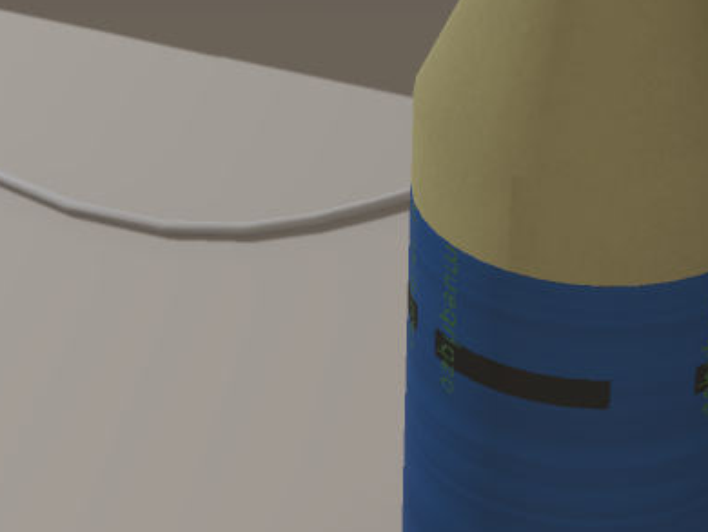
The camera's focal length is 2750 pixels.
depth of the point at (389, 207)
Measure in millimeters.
~598 millimetres
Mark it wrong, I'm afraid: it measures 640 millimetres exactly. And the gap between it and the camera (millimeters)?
640 millimetres
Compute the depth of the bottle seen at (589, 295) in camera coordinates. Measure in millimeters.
~420 millimetres
